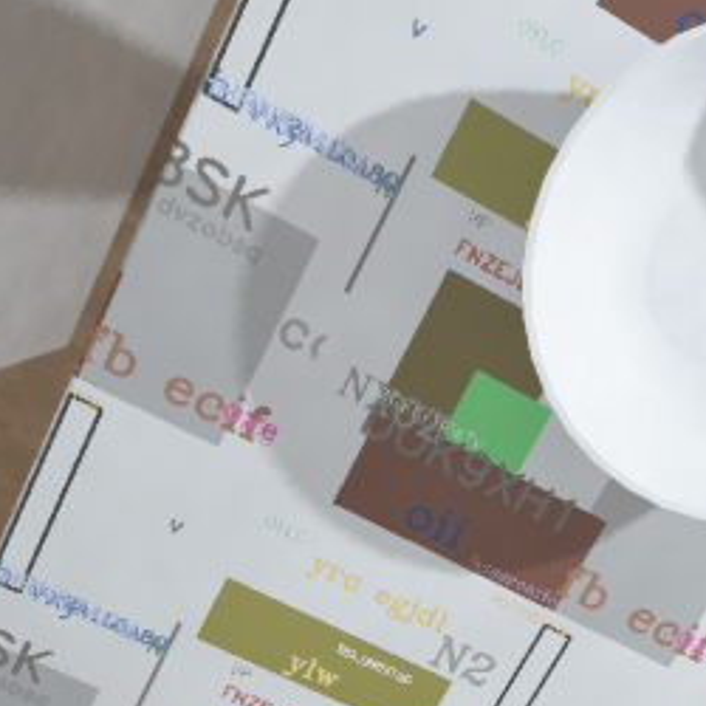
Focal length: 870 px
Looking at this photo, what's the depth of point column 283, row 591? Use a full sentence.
The distance from the camera to point column 283, row 591 is 36.4 cm.

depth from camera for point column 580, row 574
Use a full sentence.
Along the camera's viewing axis, point column 580, row 574 is 34.8 cm out.

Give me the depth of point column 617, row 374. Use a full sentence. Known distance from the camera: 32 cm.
Seen from the camera, point column 617, row 374 lies at a depth of 32 cm.

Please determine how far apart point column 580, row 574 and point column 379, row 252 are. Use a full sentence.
A string stretched from point column 580, row 574 to point column 379, row 252 would measure 15.5 cm.

